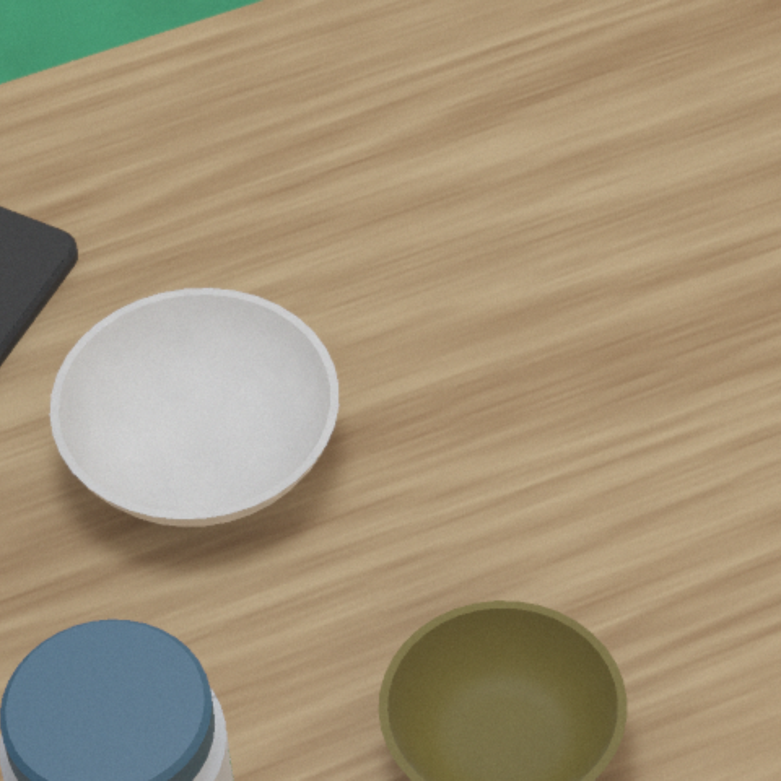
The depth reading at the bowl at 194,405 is 106.9 cm.
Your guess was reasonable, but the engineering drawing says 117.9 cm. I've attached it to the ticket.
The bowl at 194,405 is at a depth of 117.9 cm.
